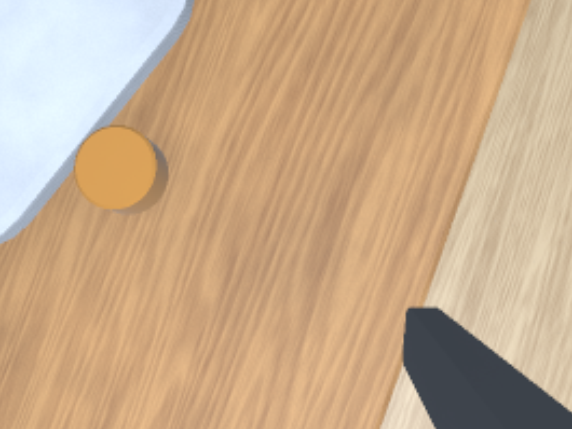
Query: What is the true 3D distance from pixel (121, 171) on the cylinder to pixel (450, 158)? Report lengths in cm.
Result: About 11.6cm
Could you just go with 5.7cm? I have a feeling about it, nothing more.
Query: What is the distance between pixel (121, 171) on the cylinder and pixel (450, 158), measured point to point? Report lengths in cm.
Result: About 11.6cm
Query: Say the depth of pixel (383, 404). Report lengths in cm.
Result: About 25.1cm
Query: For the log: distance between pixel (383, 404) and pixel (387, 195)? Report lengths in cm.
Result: About 7.2cm
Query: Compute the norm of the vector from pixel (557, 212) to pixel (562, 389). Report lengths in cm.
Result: About 27cm
